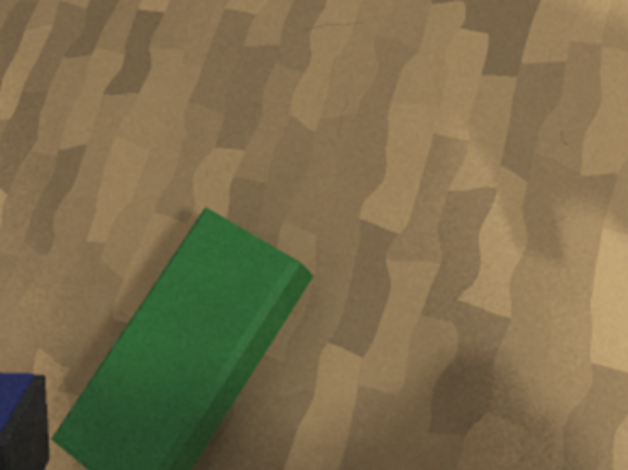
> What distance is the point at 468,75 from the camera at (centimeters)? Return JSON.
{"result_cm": 18.5}
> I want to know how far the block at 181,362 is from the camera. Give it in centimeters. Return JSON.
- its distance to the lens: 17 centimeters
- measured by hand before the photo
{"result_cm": 17}
